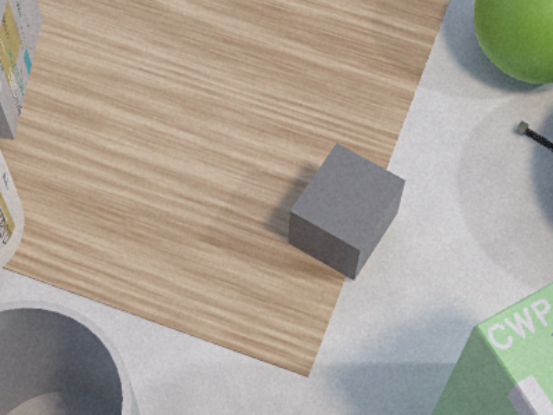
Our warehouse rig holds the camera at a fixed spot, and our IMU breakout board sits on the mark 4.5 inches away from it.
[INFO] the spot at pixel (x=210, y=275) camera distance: 21.8 inches
